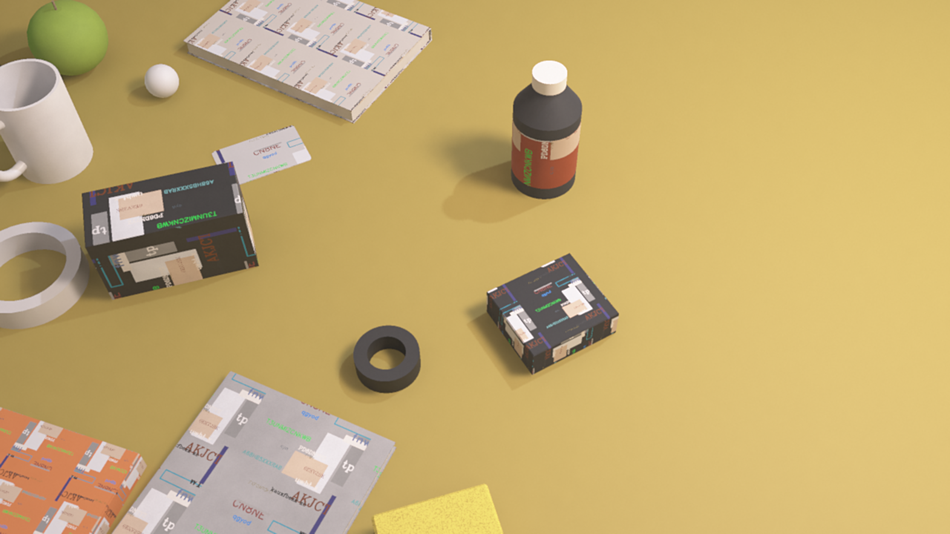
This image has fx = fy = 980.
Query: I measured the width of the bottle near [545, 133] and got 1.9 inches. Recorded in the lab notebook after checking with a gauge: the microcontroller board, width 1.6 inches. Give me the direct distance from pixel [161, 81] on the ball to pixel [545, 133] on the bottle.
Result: ~13 inches
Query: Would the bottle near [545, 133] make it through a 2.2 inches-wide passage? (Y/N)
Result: Y
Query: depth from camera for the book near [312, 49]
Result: ~32.8 inches
